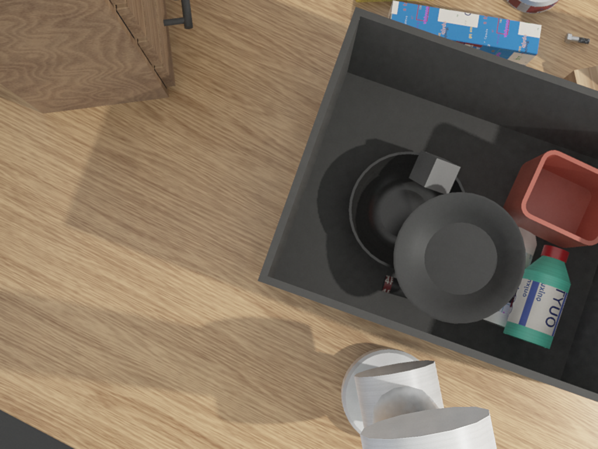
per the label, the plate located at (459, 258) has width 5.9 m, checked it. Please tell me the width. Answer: I think there's been a mix-up: it looks like 5.9 in, not 5.9 m.
